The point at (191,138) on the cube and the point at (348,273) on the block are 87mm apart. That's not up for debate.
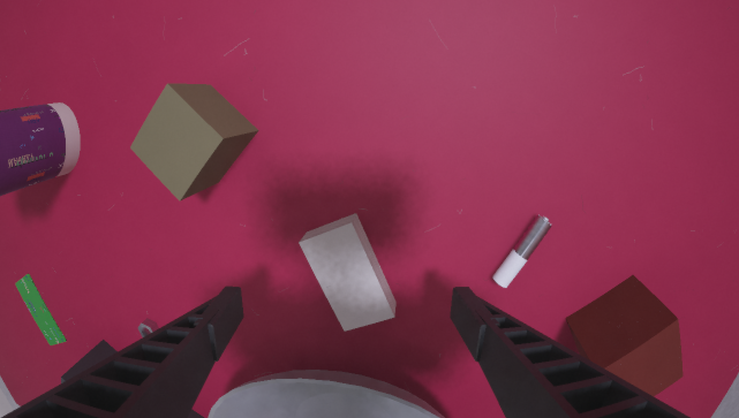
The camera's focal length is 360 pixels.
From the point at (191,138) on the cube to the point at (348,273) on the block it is 87mm.
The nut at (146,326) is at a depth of 193mm.
